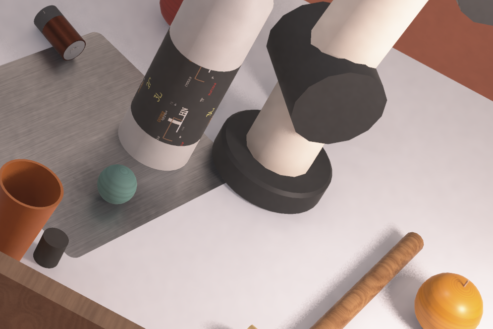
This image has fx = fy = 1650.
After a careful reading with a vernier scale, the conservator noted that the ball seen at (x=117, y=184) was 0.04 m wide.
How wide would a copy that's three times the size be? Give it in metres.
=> It works out to 0.12 m.
